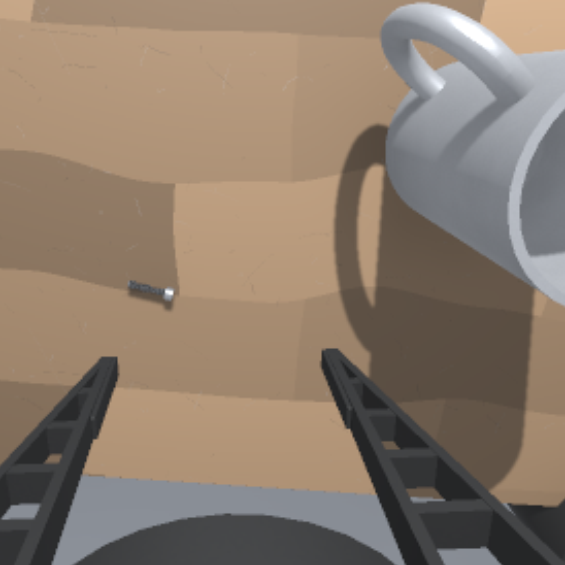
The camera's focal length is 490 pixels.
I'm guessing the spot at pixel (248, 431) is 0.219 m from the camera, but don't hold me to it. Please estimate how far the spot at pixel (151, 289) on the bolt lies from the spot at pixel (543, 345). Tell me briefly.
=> Around 0.201 m, point to point.
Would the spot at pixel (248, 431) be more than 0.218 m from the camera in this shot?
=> Yes
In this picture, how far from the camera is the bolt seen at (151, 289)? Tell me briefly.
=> It's about 0.229 m away.
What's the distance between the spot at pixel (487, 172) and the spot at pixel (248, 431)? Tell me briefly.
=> Around 0.188 m.
